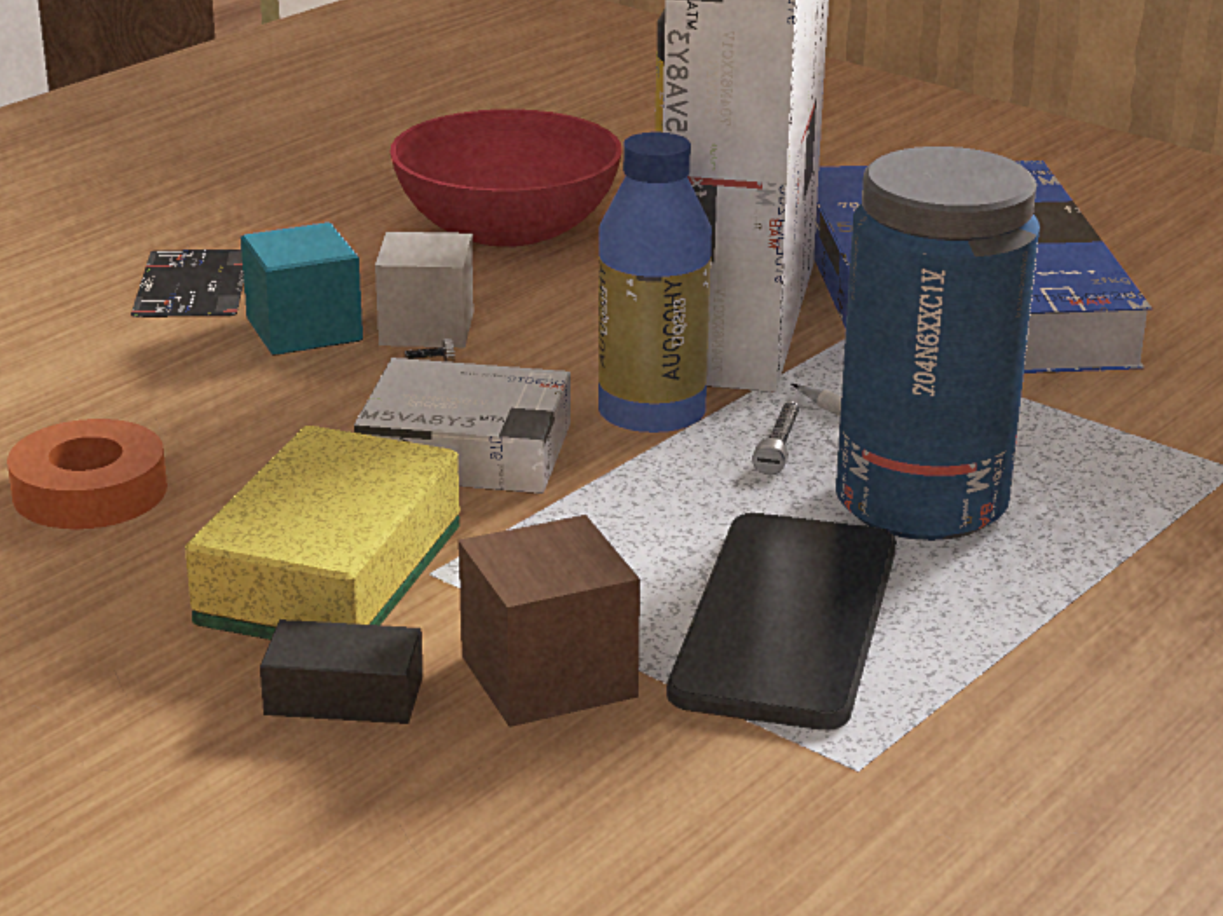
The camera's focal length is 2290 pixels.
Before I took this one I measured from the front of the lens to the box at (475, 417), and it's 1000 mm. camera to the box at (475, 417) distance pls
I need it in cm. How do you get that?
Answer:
Depth = 100.0 cm (from the question)
There's nothing to calculate: the depth is 100.0 cm.
